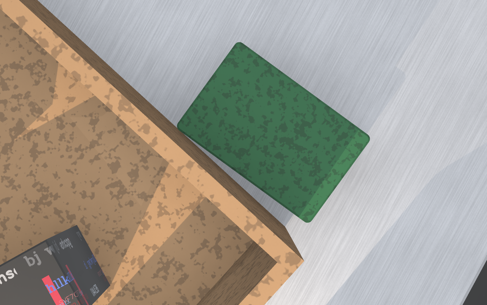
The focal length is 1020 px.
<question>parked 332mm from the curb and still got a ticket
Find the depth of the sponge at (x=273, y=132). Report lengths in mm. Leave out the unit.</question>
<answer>525</answer>
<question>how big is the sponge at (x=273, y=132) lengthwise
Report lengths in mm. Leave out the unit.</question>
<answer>85</answer>
